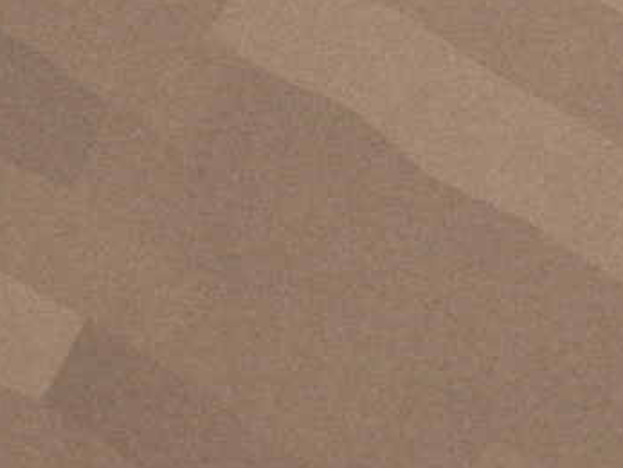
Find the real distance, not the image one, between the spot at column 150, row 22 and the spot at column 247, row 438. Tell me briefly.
Approximately 8.1cm.

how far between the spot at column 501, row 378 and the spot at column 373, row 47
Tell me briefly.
About 6.8cm apart.

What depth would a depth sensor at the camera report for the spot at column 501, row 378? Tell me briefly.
About 16.9cm from the camera.

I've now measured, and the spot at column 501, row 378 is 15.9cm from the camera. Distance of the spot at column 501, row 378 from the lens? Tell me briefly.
Depth: 15.9cm.

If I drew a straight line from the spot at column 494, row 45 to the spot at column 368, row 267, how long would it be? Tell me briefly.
Straight line: 4.4cm.

